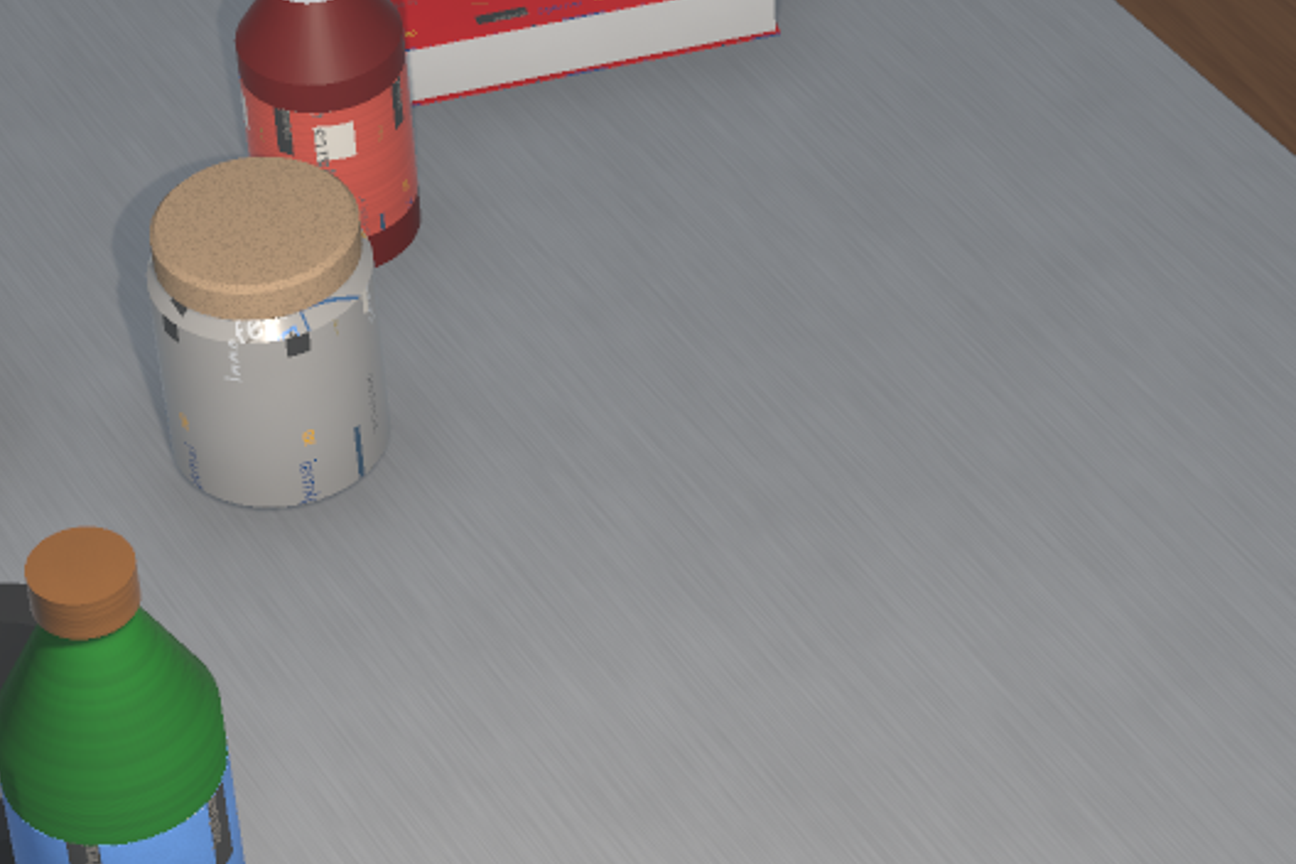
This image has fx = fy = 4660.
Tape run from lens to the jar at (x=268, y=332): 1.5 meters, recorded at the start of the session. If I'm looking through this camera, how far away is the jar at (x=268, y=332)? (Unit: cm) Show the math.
Depth ≈ 150.0 cm (given)
There's nothing to calculate: the depth is 150.0 cm.
